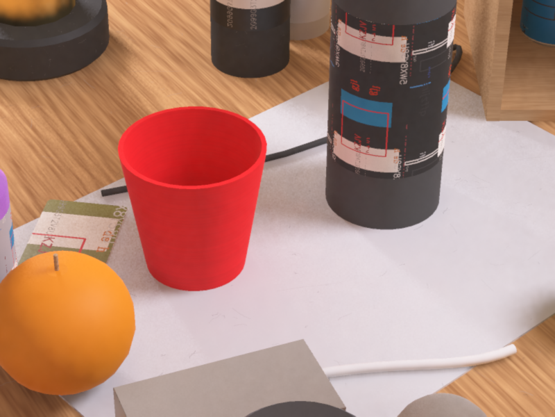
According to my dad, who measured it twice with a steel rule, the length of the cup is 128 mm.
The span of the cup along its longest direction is 128 mm.
